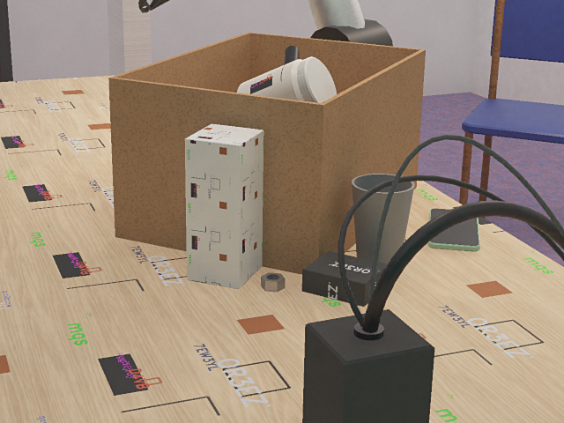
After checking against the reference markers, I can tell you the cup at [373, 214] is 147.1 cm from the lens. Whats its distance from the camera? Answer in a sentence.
The z-distance from the camera to the cup at [373, 214] is 147.1 cm.
